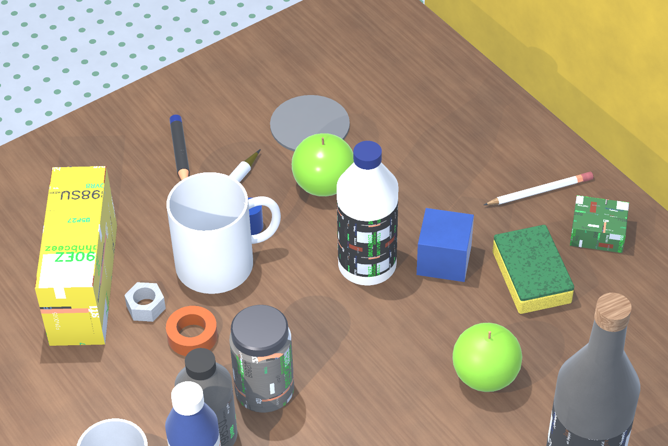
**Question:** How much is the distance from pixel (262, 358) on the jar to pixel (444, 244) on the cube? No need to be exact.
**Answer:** 1 ft

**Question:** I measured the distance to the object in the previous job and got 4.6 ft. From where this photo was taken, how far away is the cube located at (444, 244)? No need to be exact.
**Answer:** 6 ft

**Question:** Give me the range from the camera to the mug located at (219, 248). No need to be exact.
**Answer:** 5 ft

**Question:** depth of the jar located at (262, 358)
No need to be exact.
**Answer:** 5 ft

